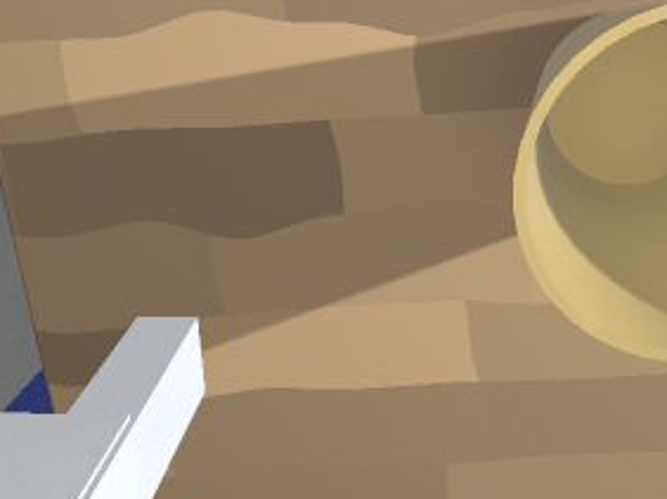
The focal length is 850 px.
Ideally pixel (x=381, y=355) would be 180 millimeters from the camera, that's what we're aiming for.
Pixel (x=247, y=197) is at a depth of 312 millimeters.
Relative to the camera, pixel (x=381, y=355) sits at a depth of 329 millimeters.
